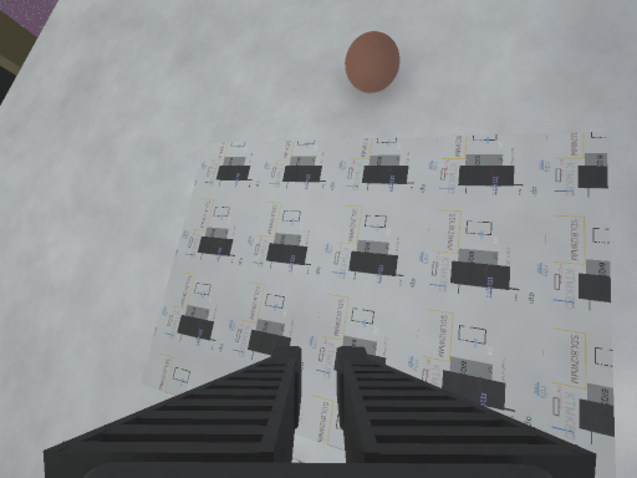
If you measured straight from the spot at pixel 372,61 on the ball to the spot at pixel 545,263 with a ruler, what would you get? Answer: approx. 16.7 centimetres
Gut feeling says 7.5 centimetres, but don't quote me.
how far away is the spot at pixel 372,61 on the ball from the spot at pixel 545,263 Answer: approx. 16.7 centimetres
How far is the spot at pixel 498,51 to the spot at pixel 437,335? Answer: approx. 20.2 centimetres
